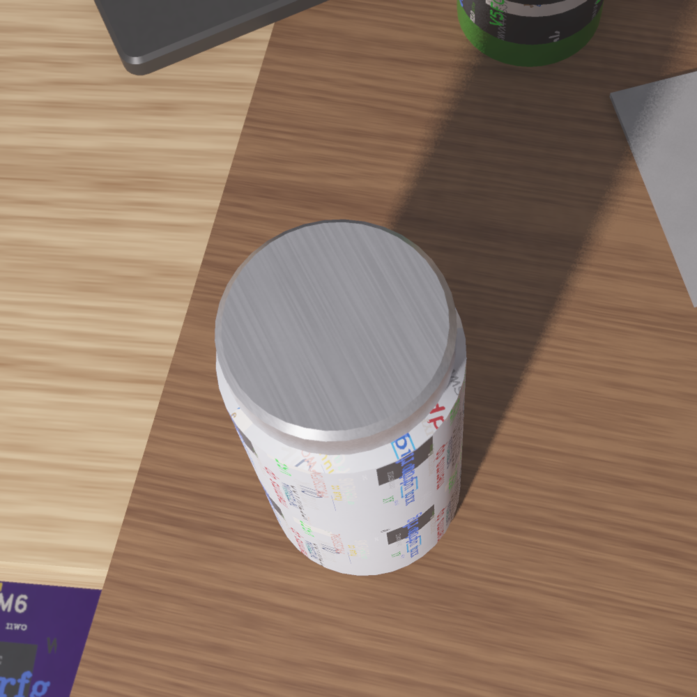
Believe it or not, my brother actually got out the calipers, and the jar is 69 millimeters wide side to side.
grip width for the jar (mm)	69
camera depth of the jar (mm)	334
